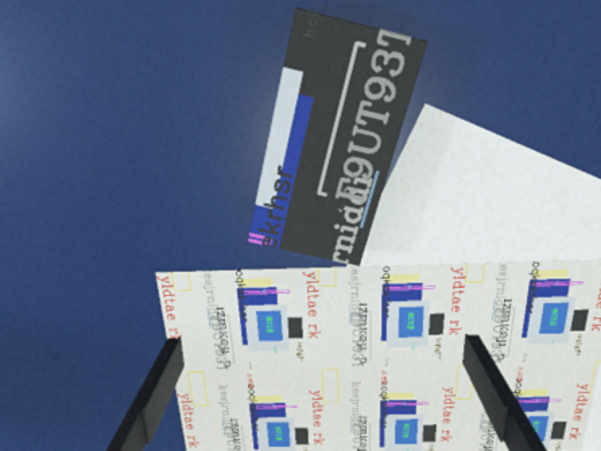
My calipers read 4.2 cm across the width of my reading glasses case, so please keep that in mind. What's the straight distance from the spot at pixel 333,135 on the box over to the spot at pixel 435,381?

About 19.5 cm

